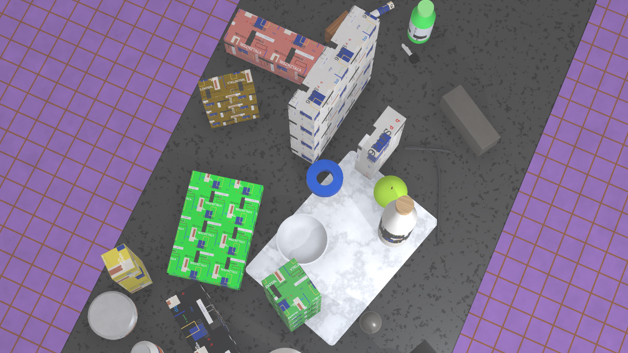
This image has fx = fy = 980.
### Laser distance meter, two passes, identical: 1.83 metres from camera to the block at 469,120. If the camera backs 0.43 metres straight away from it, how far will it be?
That would be 2.26 metres.

